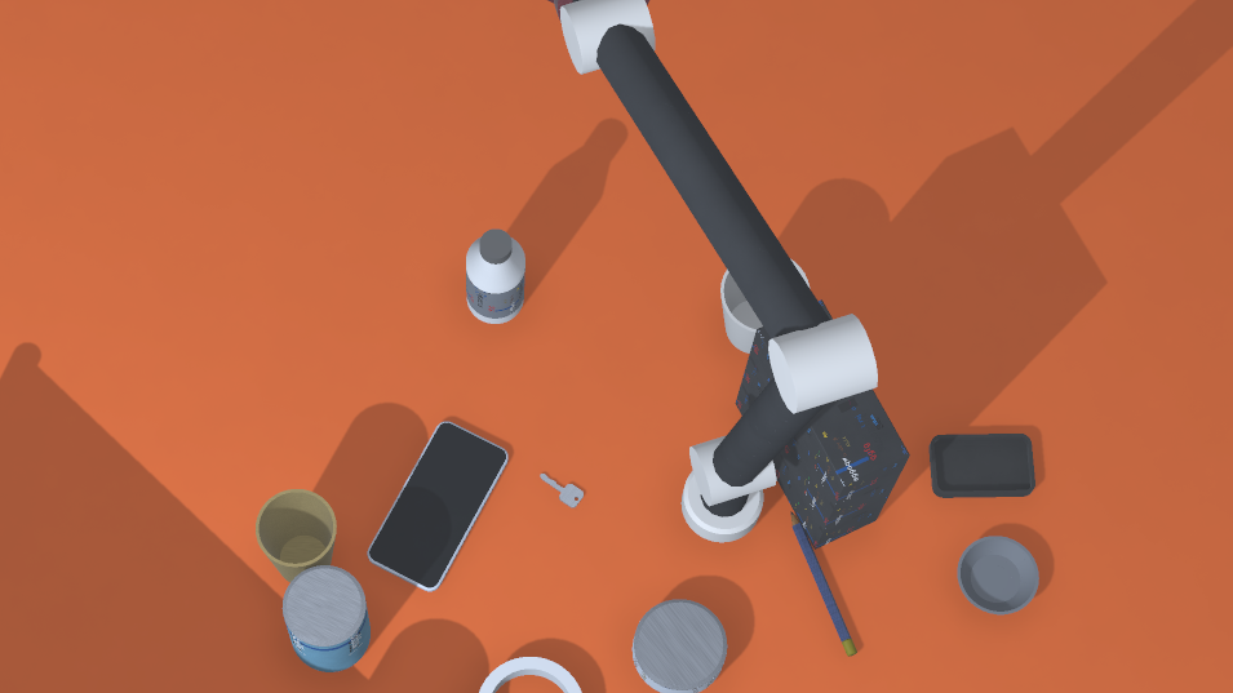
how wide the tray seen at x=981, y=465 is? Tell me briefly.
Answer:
0.06 m or so.
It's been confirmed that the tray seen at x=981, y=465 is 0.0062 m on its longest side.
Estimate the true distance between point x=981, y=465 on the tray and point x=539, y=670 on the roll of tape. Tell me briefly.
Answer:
0.47 m
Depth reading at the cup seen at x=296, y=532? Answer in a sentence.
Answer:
The camera is 2.35 m from the cup seen at x=296, y=532.
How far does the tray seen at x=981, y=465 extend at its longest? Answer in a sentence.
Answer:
I think there's been a mix-up: it looks like 0.1 m, not 0.0062 m.
